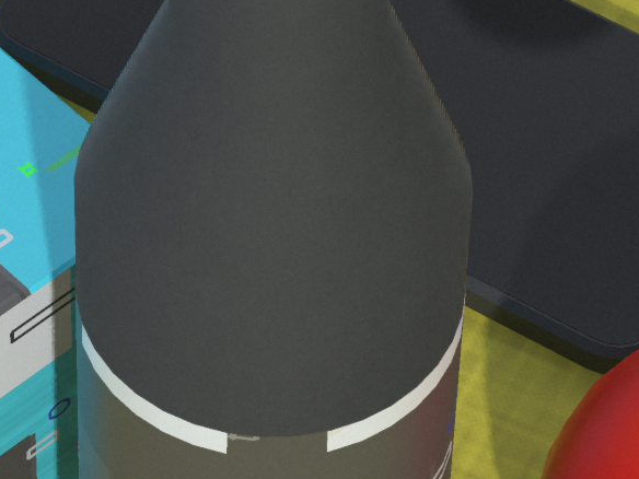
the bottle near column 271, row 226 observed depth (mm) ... 704
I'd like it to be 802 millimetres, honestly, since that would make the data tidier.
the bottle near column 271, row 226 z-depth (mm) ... 704
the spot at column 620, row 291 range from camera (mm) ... 888
